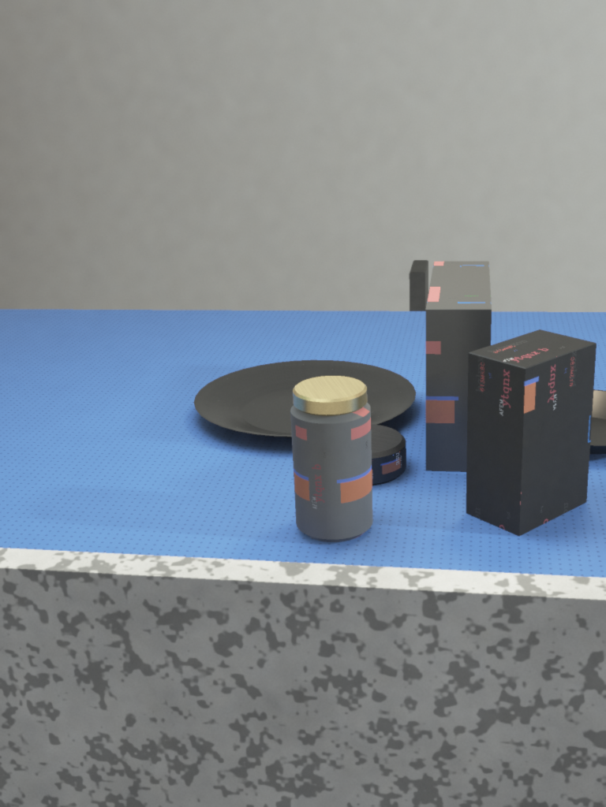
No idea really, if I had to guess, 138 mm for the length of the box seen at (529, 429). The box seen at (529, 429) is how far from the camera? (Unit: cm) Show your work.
True size ≈ 18.4 cm
Edge pixels: (521, 534), (533, 331)
Size in pixels = √((533 − 521)² + (534 − 331)²) = 203 px
Focal length ≈ 1010 px
Distance from the camera = focal length × true size ÷ size in pixels = 1010 × 18.4 ÷ 203 = 91.5 cm
